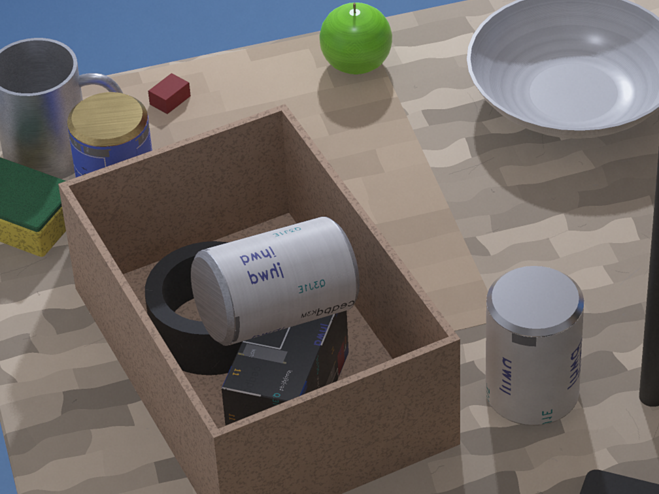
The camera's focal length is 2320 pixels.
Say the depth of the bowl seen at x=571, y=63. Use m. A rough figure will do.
2.1 m
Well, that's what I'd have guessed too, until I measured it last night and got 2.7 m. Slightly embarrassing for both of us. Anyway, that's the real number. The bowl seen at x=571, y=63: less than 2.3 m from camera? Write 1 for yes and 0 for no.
0
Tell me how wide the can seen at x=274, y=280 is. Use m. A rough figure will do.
0.1 m
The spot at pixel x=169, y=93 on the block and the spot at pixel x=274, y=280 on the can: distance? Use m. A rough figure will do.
0.5 m
